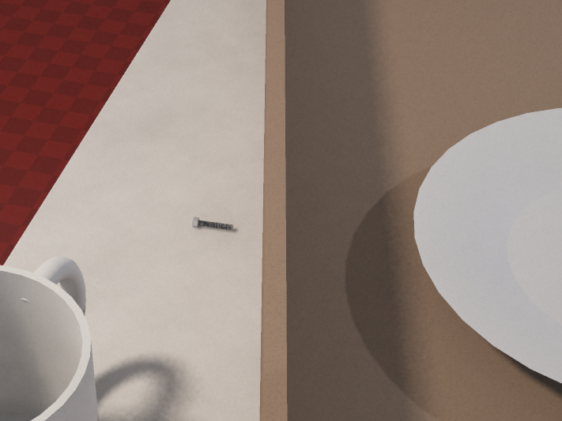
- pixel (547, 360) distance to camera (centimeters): 52
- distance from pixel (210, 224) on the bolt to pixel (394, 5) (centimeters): 24
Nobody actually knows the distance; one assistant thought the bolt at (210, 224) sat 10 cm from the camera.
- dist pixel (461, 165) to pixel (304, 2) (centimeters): 20
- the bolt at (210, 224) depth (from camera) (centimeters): 61
